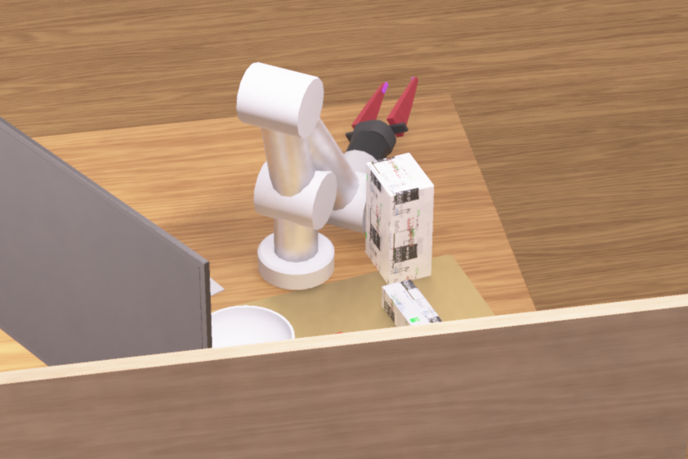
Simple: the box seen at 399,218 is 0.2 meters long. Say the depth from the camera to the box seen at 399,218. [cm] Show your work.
Real size ≈ 20.0 cm (from the question)
Edges: (398, 281), (400, 156)
Apparent size = sqrt((400 - 398)^2 + (281 - 156)^2) = 125 px
Focal length ≈ 2510 px
Depth = focal length * real size / apparent size = 2510 * 20.0 / 125 = 401.6 cm
